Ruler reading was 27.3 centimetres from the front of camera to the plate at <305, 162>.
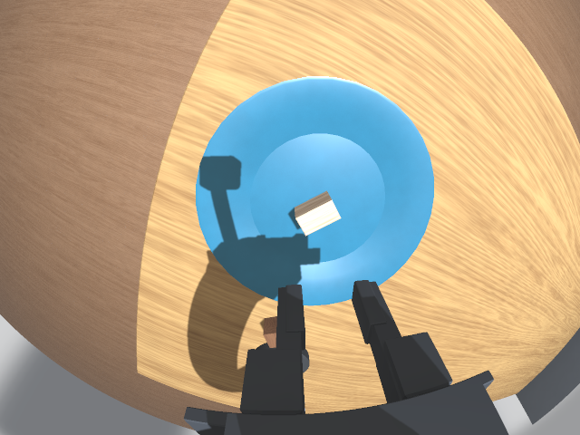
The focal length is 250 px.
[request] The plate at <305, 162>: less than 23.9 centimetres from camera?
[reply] Nope
